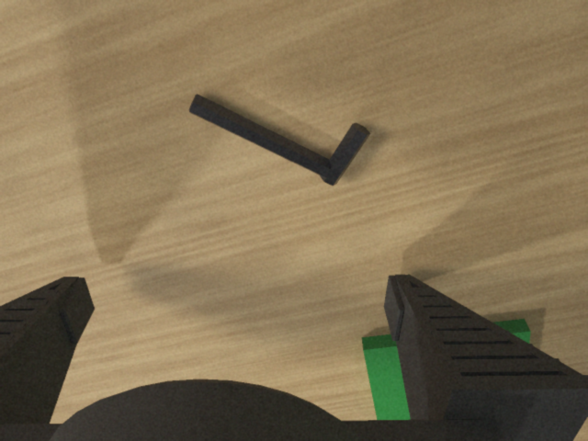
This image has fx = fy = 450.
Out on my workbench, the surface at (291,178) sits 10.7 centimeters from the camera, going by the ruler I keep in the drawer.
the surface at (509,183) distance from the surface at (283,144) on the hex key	5.4 centimeters
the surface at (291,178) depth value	10.7 centimeters
